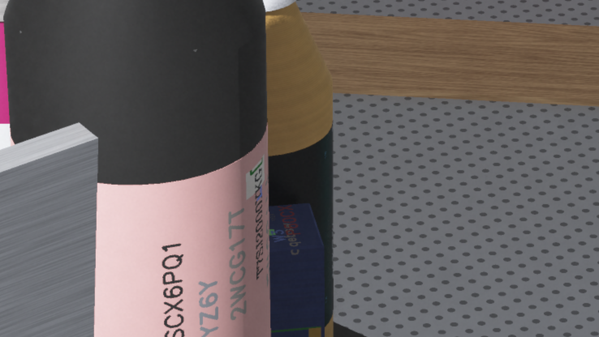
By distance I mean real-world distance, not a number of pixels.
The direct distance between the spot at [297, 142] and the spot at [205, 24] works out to 159 mm.
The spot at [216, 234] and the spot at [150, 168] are 32 mm apart.
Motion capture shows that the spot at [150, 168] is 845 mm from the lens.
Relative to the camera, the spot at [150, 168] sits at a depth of 845 mm.
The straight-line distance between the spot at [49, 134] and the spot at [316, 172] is 290 mm.
